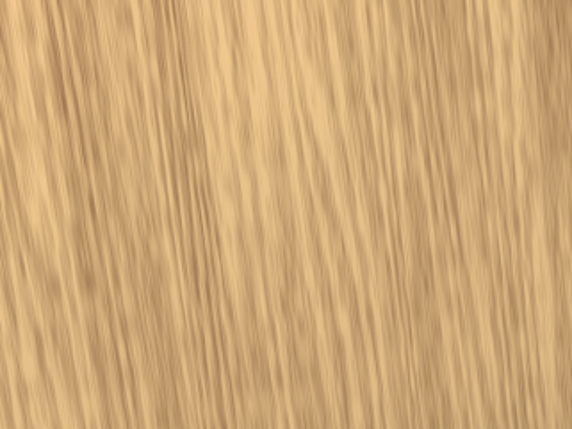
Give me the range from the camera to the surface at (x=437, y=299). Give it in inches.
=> 16.6 in from the camera.
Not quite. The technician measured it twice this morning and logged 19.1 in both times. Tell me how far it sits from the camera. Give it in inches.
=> 19.1 in.
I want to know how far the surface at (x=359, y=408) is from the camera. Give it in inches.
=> 19.4 in from the camera.
